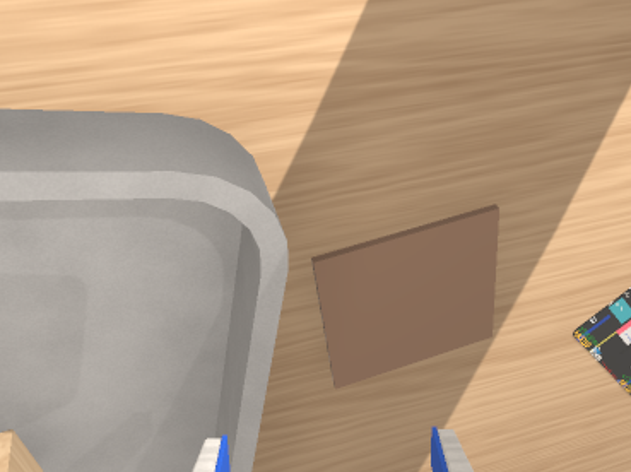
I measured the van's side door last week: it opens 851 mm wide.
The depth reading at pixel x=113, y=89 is 165 mm.
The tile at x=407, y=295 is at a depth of 239 mm.
